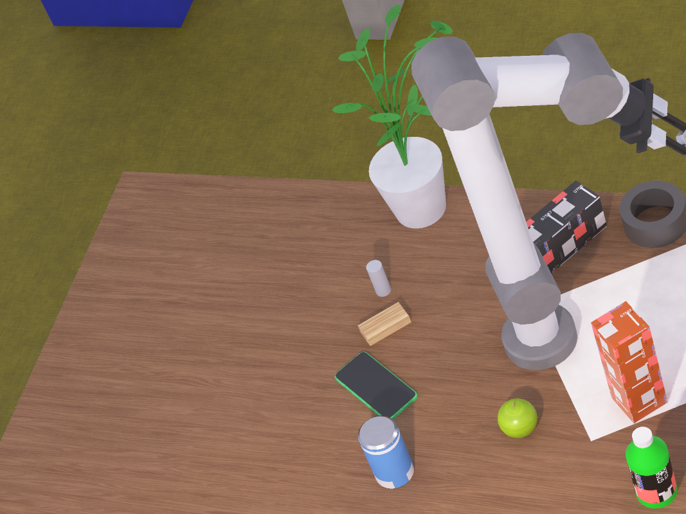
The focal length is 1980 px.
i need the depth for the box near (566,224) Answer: 3.41m.
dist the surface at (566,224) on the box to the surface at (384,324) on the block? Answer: 0.36m.
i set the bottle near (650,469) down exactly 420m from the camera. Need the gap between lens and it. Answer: It looks closer to 3.01m, so I'd double-check that 420m.
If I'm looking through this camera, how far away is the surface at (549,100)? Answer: 2.93m.
